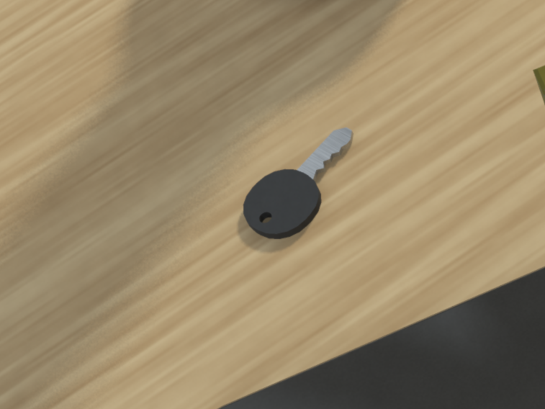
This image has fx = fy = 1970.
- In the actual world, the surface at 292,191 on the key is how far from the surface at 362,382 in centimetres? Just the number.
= 7.8
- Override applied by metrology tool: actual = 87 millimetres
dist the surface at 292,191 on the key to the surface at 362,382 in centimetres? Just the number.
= 8.7
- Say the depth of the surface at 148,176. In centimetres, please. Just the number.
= 69
